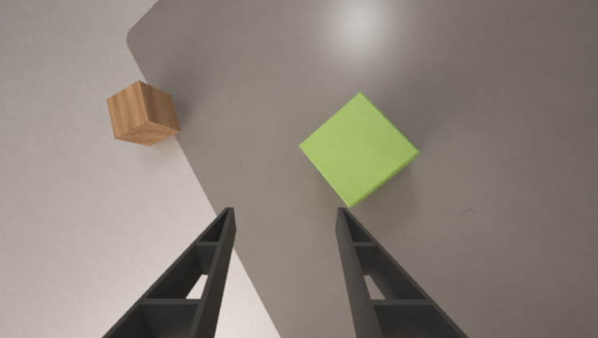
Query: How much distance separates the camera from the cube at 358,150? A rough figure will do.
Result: 15 centimeters
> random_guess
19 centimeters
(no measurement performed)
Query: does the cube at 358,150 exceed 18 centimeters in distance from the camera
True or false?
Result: false
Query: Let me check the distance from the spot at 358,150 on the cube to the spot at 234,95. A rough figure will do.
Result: 13 centimeters
